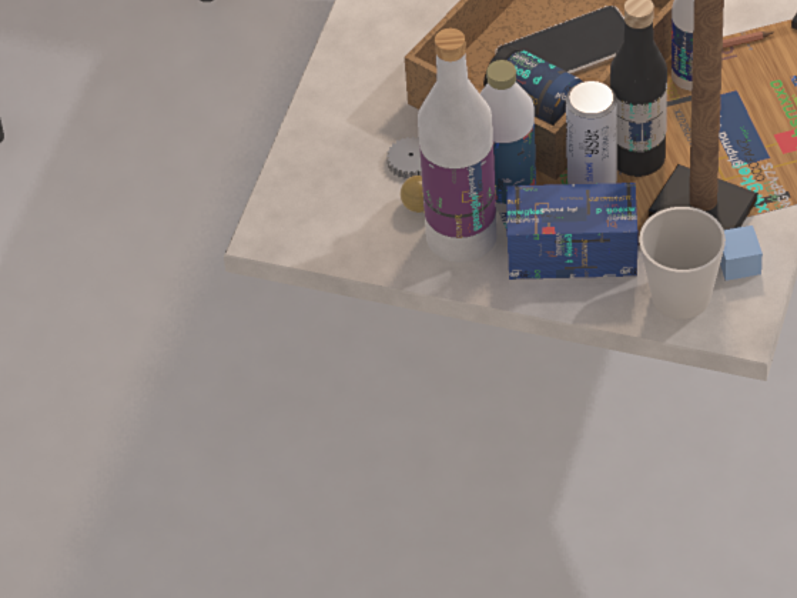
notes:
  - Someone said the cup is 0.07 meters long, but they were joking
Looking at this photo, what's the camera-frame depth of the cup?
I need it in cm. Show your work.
Actual size: about 11.6 cm
Opposite edges: (682, 207), (682, 318)
Size in the image = 318 - 207 = 111 px
Focal length: about 3230 px
Depth = focal length * actual size / size in the image = 3230 * 11.6 / 111 = 337.5 cm
